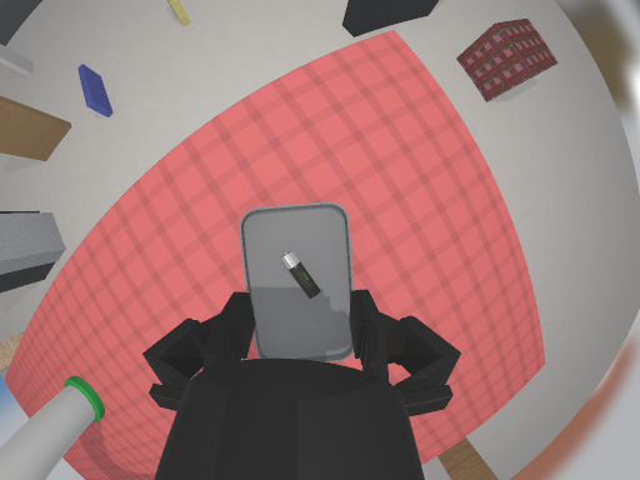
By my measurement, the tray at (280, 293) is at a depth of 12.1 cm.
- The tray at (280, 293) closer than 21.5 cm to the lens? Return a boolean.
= True
